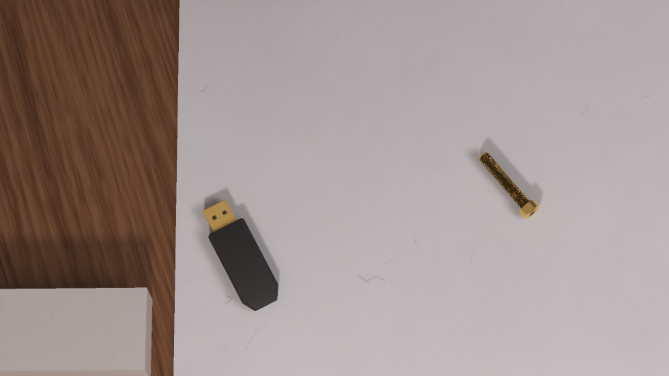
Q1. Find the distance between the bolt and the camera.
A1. Approximately 1153 millimetres

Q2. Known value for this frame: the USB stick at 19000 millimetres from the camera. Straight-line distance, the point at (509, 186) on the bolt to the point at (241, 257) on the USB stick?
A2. Approximately 130 millimetres

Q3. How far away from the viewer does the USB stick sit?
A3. I think there's been a mix-up: it looks like 1140 millimetres, not 19000 millimetres.

